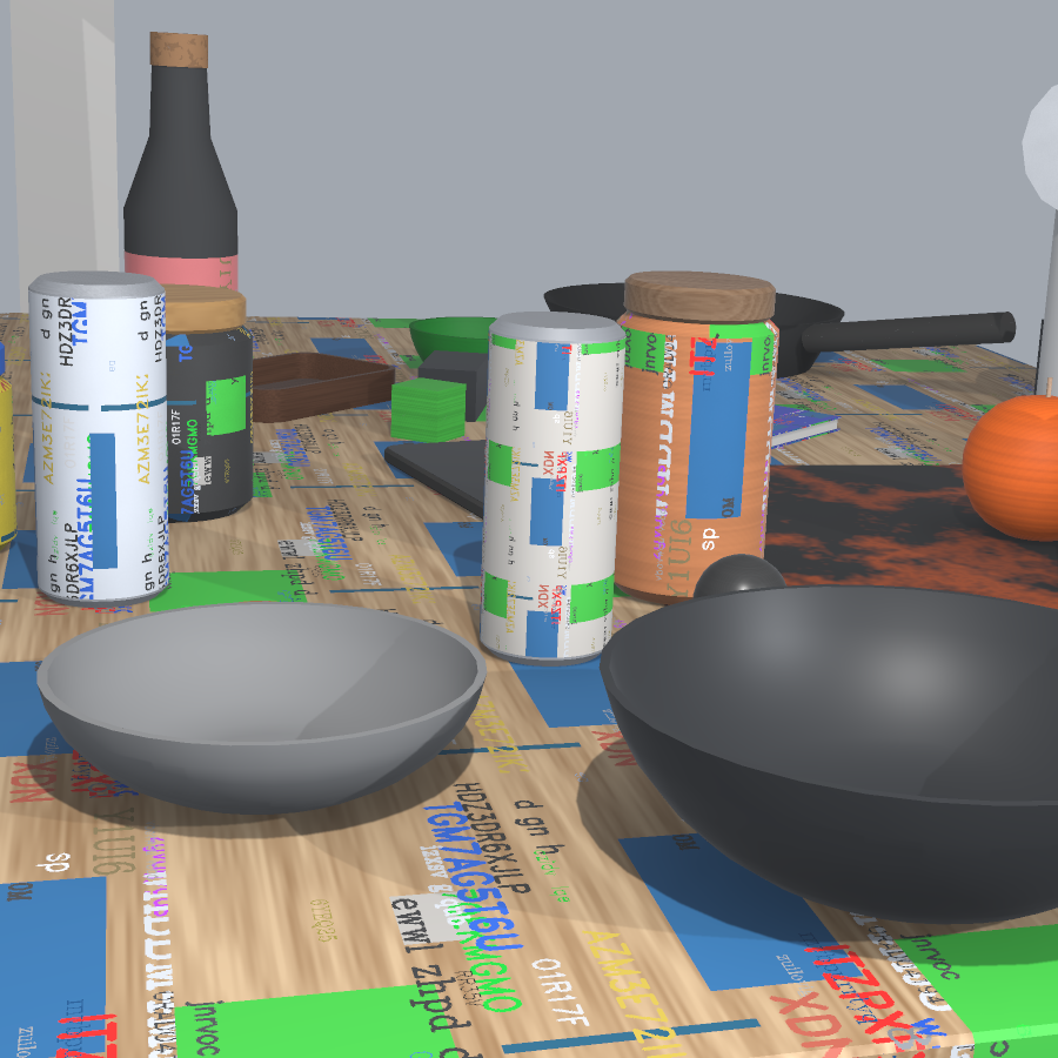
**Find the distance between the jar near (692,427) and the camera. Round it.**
about 78 centimetres

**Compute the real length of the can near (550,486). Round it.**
about 14 centimetres

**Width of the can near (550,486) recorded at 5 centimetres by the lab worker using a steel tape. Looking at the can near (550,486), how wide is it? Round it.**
5 centimetres

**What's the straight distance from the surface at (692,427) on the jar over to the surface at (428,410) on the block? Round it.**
about 35 centimetres

